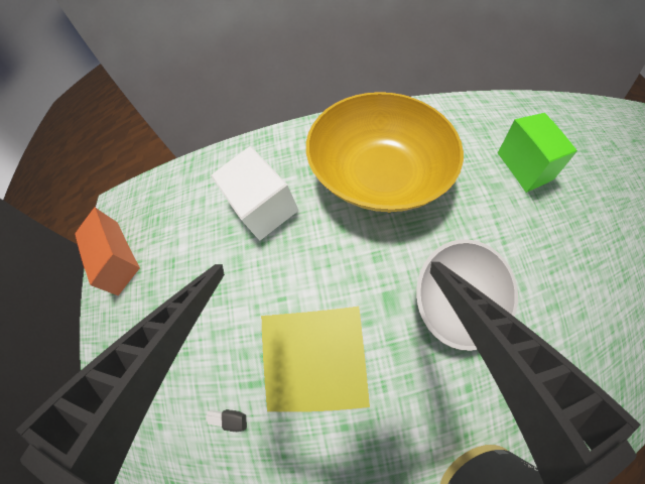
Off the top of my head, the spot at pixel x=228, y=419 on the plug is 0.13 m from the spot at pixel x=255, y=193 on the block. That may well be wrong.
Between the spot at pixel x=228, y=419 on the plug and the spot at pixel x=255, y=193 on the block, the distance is 0.183 m.
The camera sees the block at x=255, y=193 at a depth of 0.209 m.
